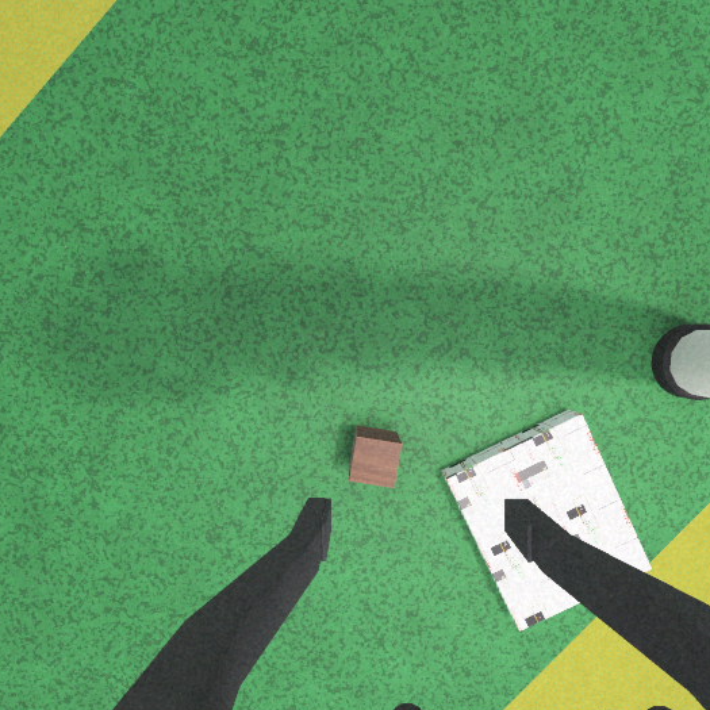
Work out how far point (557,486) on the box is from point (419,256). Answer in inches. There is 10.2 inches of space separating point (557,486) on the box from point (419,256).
10.2 inches
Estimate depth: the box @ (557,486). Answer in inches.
14.3 inches
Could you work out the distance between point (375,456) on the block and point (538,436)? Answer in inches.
6.3 inches
